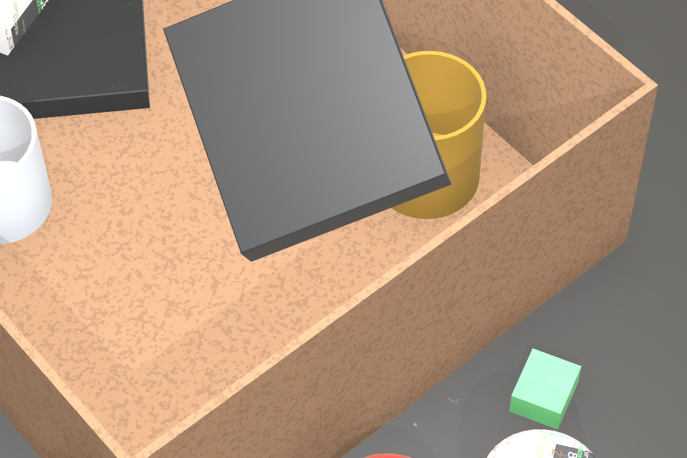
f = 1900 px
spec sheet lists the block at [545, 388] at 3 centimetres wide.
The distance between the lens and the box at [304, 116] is 105 centimetres.
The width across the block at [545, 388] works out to 3 centimetres.
